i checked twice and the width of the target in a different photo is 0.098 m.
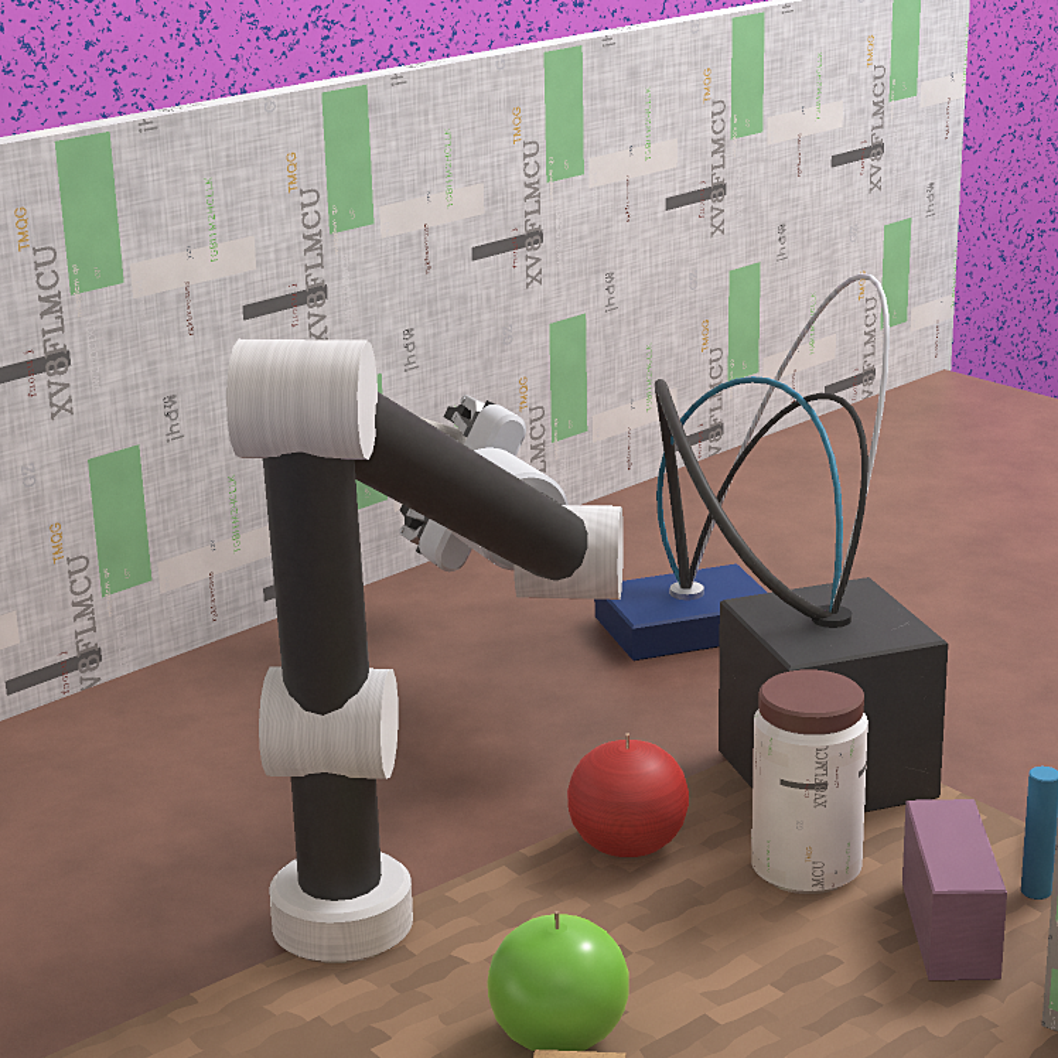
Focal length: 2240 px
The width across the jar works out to 0.07 m.
